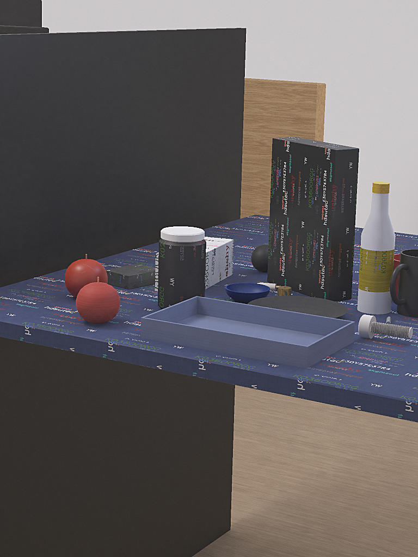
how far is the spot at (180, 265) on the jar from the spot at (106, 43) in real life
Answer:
0.67 metres.
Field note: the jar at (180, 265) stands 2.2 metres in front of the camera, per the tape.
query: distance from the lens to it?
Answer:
2.2 metres.
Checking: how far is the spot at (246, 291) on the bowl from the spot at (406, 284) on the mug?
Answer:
0.3 metres.
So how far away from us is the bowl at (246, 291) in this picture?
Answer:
2.36 metres.
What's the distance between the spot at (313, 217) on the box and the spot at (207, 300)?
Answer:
0.29 metres.
